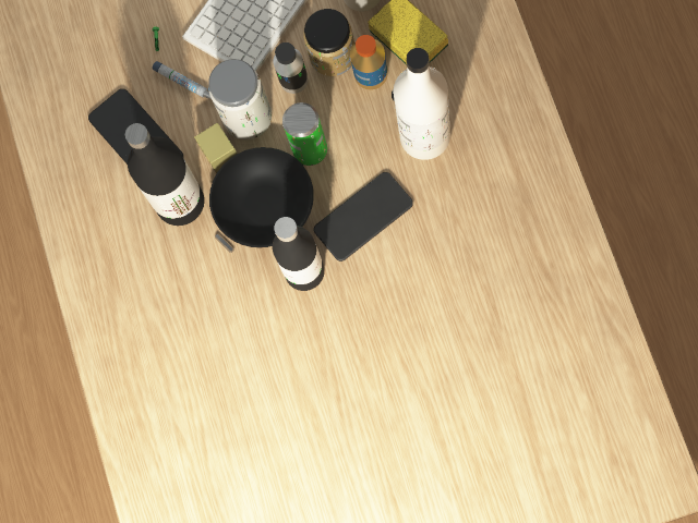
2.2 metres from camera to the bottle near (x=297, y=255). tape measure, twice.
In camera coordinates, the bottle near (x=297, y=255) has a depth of 2.2 metres.
